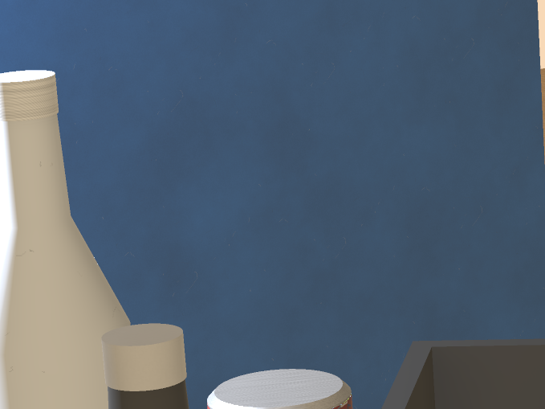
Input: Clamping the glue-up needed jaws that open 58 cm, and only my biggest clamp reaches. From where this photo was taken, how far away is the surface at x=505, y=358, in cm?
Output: 121.8
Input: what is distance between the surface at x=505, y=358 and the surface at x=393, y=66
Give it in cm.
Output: 44.7
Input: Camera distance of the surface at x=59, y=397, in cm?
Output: 102.4
